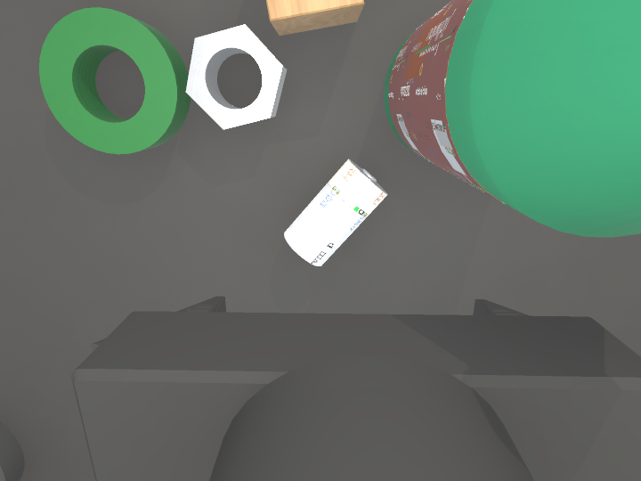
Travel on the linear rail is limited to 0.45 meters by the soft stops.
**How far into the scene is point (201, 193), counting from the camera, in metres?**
0.21 meters

